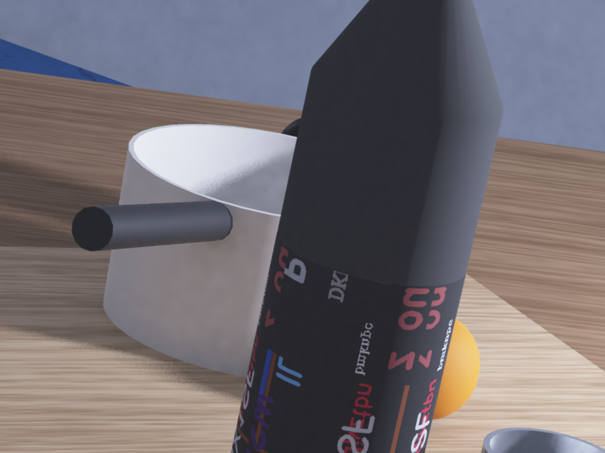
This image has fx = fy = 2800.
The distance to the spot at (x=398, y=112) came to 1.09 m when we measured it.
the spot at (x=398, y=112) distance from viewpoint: 1.09 m.
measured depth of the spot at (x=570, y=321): 1.58 m.
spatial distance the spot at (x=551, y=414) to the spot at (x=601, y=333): 0.16 m.
